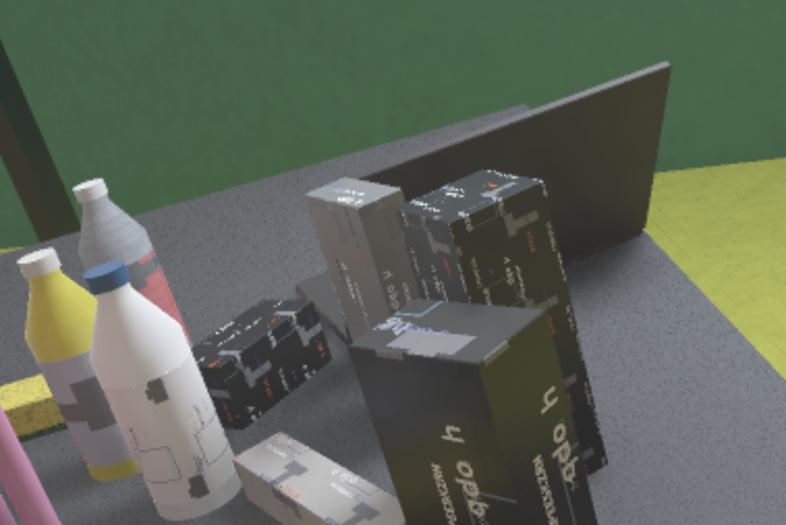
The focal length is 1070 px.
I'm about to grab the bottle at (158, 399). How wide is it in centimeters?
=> 6.8 centimetres
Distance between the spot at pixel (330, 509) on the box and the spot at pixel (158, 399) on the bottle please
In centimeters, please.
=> 16.8 centimetres
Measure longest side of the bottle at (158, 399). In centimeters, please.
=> 20.1 centimetres
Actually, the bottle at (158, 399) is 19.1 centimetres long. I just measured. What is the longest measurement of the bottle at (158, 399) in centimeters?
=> 19.1 centimetres
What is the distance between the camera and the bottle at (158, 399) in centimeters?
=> 73.7 centimetres
